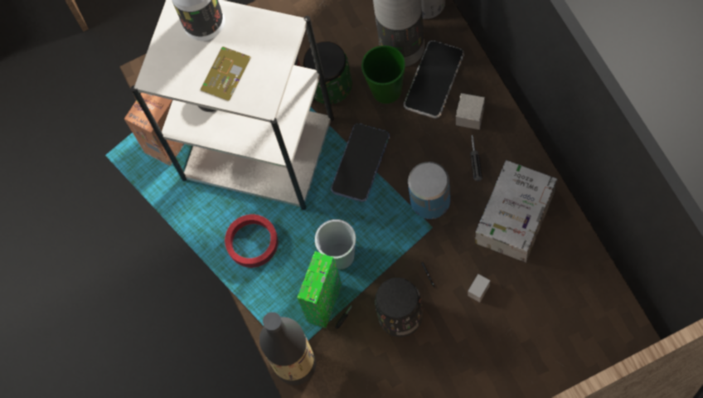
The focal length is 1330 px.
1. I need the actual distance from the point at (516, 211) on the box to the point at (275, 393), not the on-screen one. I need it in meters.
It comes to 0.9m.
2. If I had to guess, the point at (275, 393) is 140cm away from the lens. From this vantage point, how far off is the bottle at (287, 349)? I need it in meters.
Depth: 2.21m.
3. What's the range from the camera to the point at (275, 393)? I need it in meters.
That's 3.05m.
